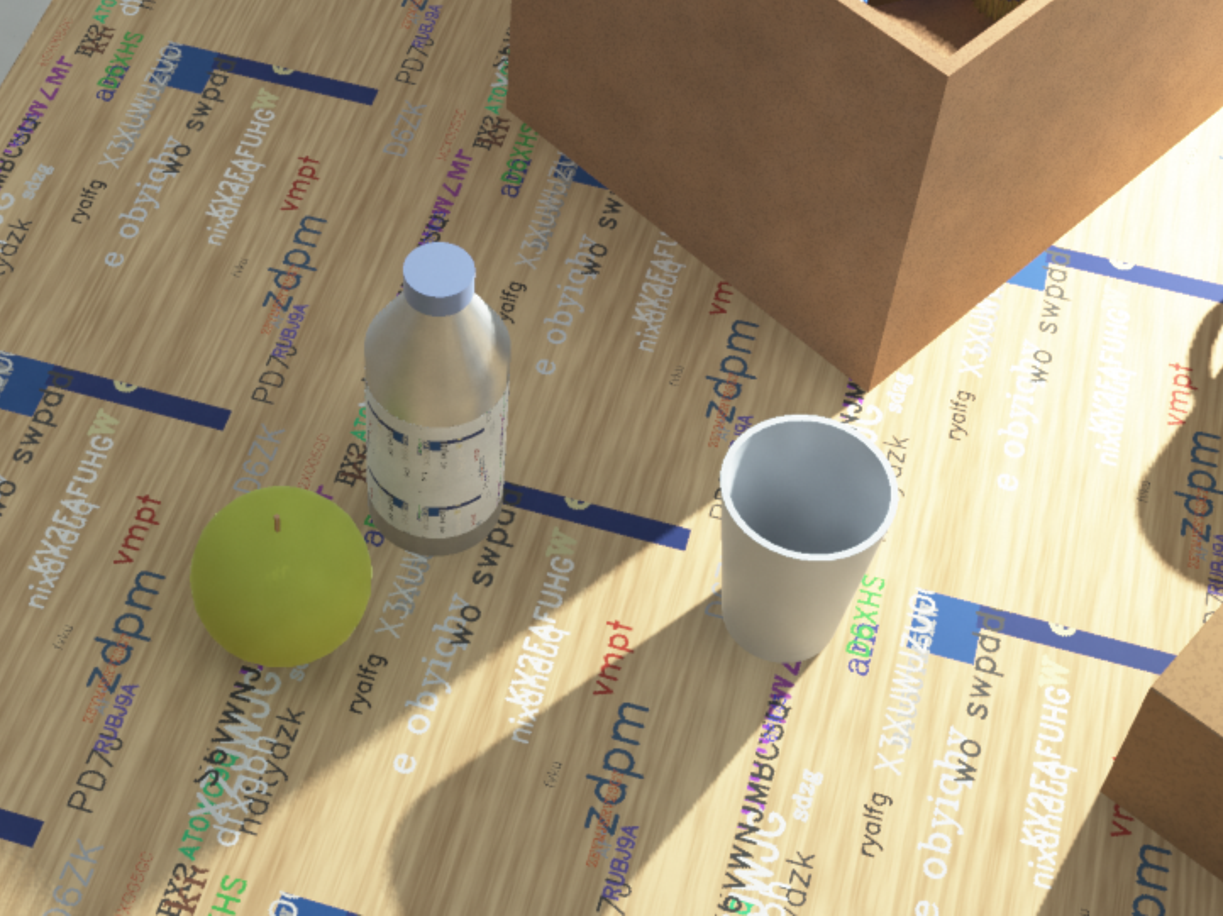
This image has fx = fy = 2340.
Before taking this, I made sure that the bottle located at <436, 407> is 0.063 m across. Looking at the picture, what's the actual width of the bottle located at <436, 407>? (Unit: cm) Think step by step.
True span = 6.3 cm (from the question)
No estimate is needed, so the answer is 6.3 cm.
